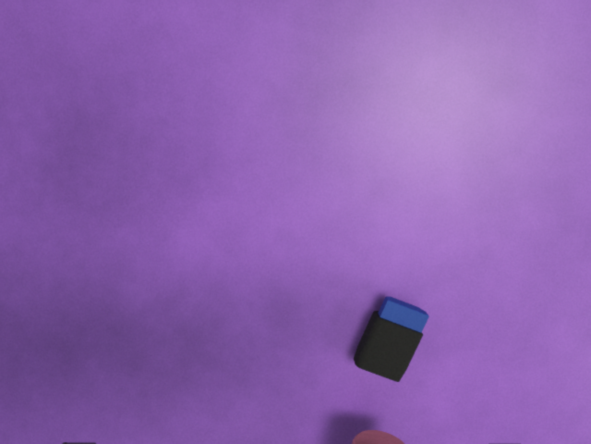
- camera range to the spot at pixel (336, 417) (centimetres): 25
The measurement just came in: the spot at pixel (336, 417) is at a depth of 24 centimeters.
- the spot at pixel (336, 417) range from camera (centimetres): 24
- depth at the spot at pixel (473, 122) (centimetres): 21
